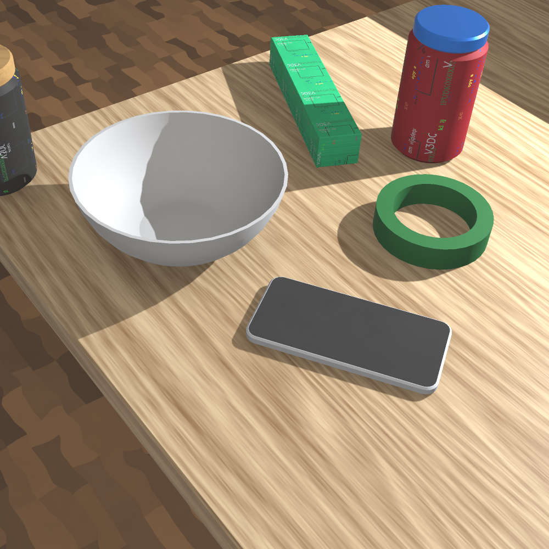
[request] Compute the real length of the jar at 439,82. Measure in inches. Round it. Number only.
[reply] 6
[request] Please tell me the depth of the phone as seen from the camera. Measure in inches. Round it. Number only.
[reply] 26
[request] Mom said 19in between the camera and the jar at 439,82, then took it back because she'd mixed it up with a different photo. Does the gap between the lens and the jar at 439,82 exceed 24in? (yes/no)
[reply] yes
